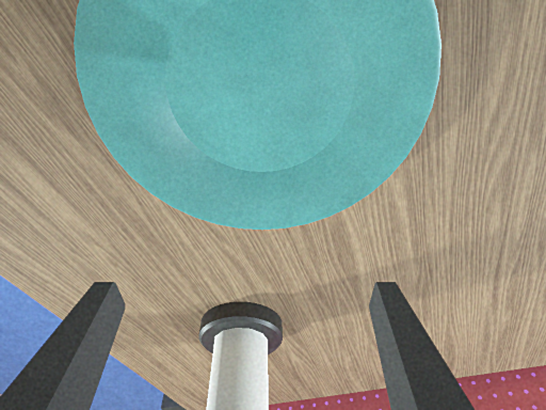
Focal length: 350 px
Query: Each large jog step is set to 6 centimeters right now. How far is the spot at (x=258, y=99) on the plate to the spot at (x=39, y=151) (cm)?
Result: 15 centimeters.
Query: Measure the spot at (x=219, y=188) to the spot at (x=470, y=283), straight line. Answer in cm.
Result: 27 centimeters.
